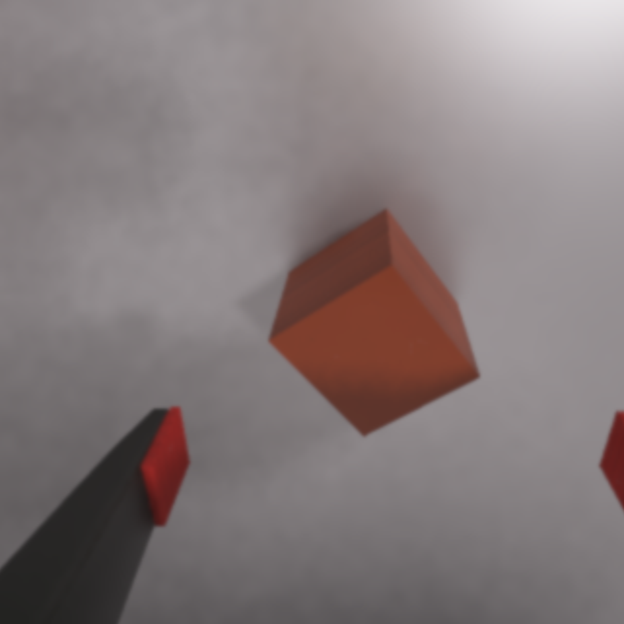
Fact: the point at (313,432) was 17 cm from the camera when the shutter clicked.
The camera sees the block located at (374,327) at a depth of 10 cm.
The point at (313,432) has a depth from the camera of 17 cm.
